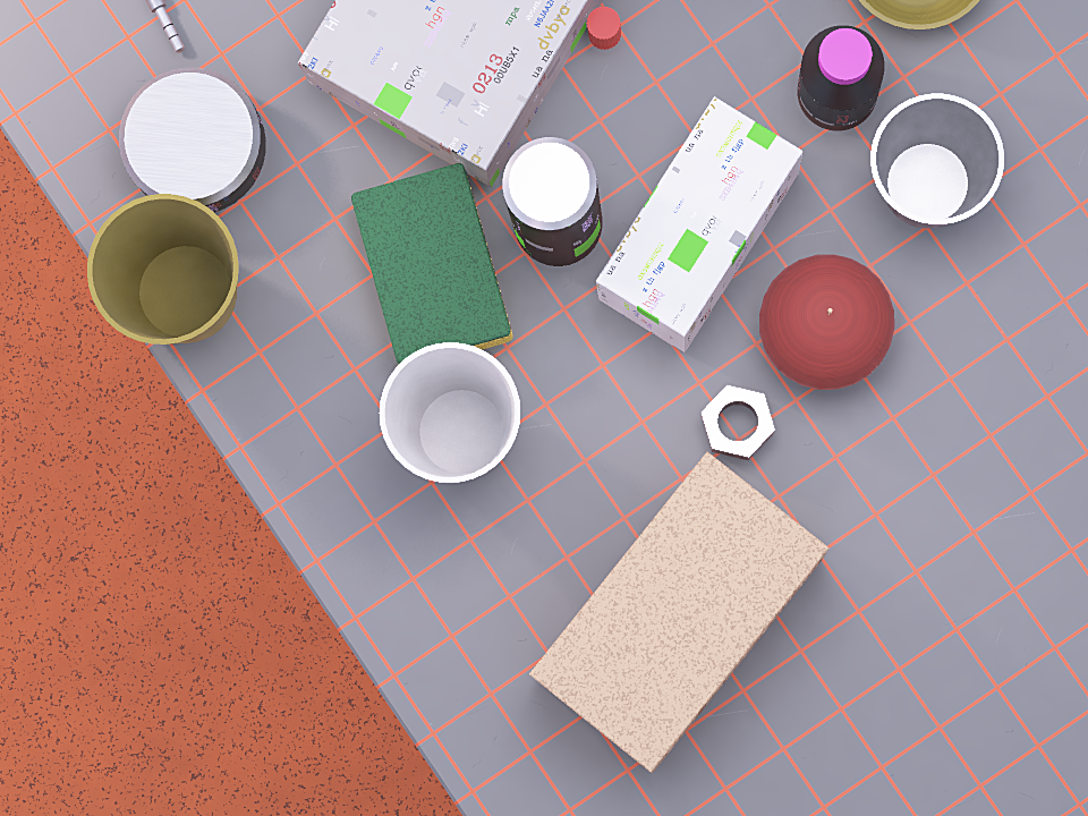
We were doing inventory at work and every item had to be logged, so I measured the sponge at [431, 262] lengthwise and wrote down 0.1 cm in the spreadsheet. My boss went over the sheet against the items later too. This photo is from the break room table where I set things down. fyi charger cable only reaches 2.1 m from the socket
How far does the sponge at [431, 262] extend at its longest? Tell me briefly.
I think there's been a mix-up: it looks like 0.1 m, not 0.1 cm.
